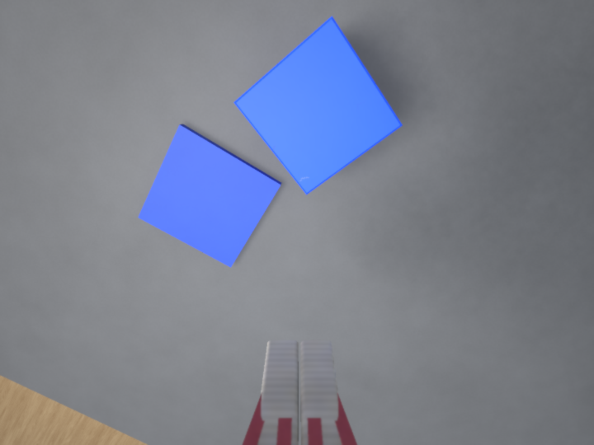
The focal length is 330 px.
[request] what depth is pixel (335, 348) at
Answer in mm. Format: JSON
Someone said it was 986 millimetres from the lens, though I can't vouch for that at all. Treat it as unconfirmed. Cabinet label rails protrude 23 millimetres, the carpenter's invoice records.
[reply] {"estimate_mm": 204}
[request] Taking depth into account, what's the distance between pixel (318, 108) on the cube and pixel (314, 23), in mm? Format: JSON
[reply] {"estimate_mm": 53}
